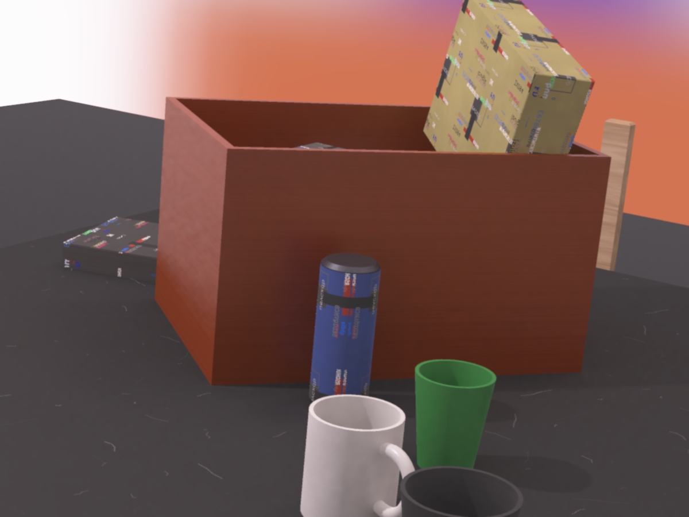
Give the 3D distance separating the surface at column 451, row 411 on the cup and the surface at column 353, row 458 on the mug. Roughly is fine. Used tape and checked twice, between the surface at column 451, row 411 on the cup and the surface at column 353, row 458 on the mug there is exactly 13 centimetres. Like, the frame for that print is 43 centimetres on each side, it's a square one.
13 centimetres.
